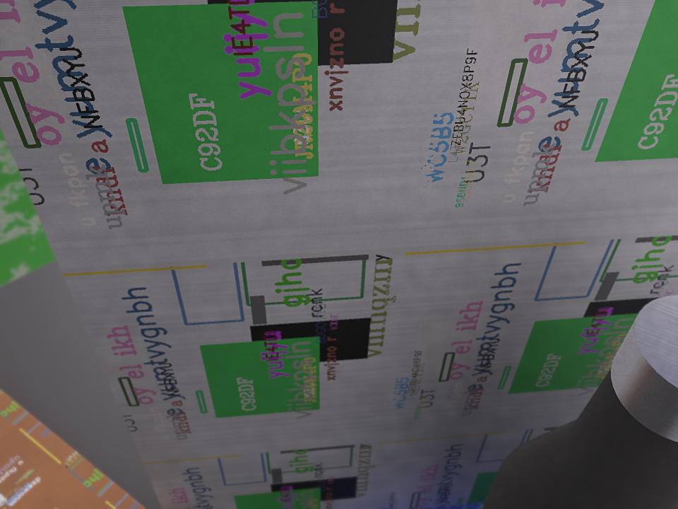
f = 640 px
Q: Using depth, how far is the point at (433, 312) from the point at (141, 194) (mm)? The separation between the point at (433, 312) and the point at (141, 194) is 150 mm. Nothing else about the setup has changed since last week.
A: 150
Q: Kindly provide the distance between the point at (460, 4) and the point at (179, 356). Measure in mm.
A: 210
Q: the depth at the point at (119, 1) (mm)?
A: 192
